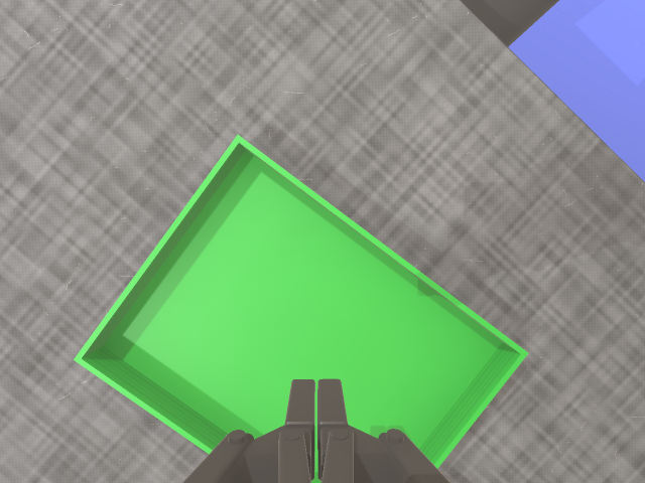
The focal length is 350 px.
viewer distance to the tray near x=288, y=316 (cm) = 21.9
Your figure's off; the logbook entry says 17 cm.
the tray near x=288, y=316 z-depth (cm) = 17
